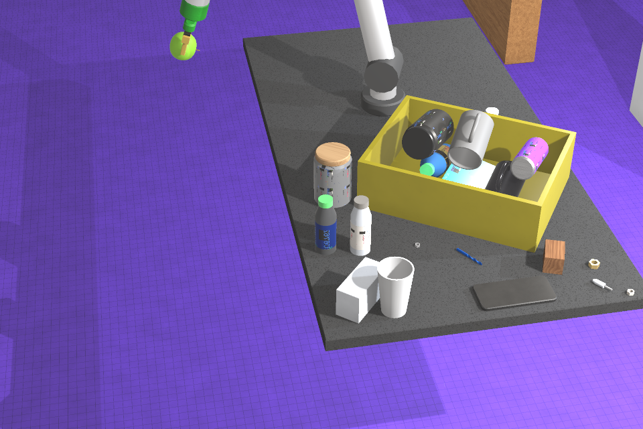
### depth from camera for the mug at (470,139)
around 2.32 m

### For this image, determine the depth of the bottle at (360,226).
around 2.19 m

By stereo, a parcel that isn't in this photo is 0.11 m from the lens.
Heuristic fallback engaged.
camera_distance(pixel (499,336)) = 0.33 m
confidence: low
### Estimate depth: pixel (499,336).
around 3.02 m

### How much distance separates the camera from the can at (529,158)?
around 2.26 m

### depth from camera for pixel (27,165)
around 3.7 m

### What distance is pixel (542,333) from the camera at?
around 3.03 m

